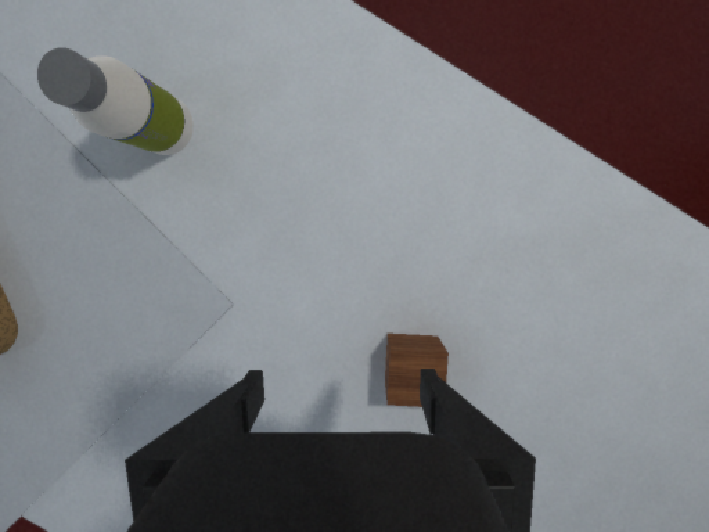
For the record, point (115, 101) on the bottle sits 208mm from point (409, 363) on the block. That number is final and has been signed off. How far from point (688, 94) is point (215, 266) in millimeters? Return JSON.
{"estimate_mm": 1149}
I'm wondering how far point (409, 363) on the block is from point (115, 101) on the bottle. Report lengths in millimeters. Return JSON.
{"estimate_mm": 208}
